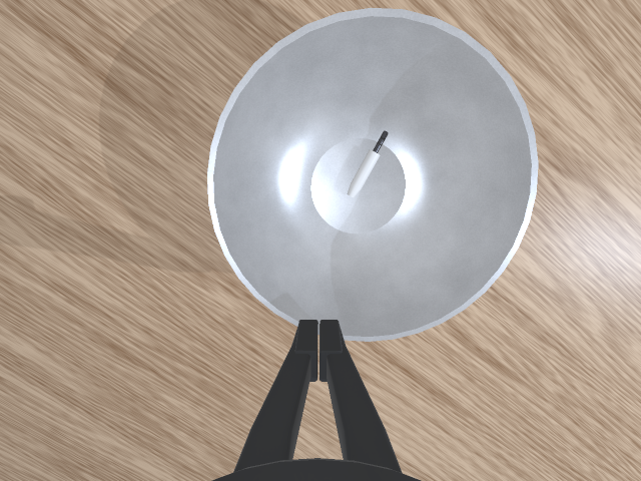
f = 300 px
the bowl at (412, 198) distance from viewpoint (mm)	198
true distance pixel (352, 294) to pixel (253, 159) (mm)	102
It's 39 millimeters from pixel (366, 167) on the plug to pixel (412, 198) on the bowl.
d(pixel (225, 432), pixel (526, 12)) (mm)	372
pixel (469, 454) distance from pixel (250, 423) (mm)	192
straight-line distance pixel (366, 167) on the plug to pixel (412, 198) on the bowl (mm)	39
